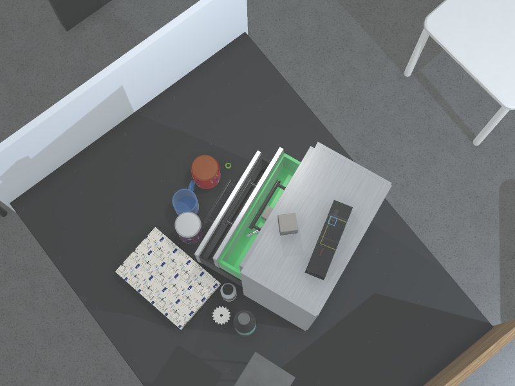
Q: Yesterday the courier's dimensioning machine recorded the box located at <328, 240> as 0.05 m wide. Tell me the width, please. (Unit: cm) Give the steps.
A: Actual span = 5.0 cm, as given
No estimate is needed, so the answer is 5.0 cm.
